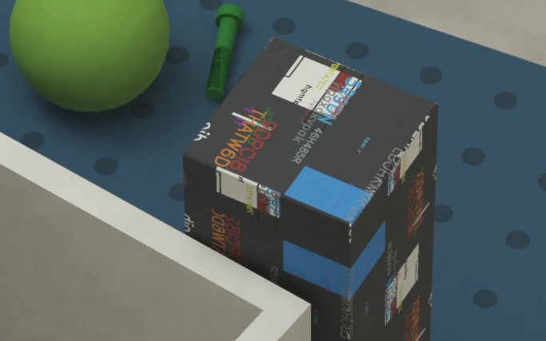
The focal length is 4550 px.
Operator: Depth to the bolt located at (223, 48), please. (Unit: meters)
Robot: 2 metres.
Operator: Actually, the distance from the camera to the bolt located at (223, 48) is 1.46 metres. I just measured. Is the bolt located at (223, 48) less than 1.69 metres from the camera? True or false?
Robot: True.
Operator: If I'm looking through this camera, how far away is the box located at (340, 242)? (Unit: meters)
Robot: 1.22 metres.
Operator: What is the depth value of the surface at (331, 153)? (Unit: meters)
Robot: 1.23 metres.
